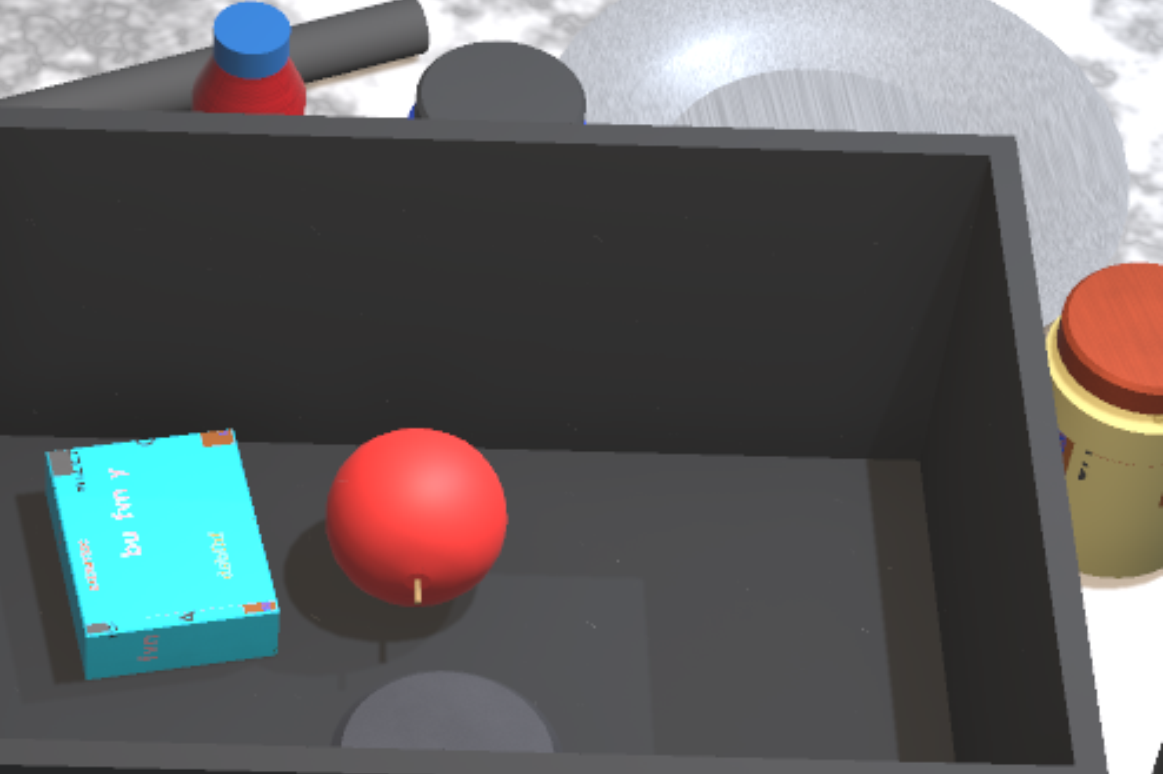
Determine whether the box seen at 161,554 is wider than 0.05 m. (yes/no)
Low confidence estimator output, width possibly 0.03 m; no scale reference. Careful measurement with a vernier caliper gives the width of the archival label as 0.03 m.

Yes.

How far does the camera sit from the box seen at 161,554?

1.62 m.

